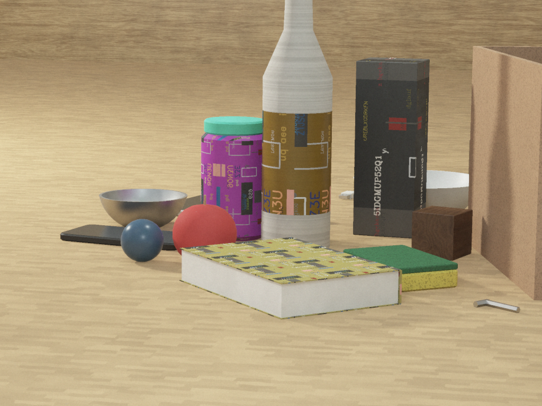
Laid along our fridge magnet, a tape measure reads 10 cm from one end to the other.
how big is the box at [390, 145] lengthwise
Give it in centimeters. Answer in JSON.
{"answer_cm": 20}
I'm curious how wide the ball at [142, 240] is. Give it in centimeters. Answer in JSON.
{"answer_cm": 4}
